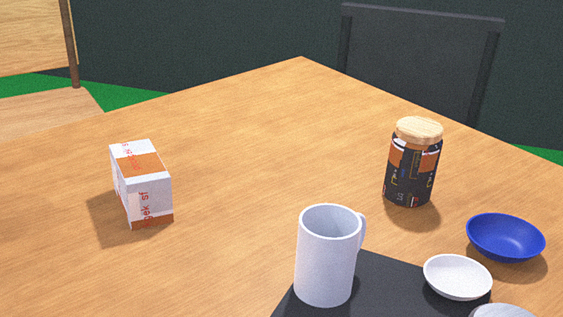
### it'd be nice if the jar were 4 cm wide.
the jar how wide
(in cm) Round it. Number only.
7

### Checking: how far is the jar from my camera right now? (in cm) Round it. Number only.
86

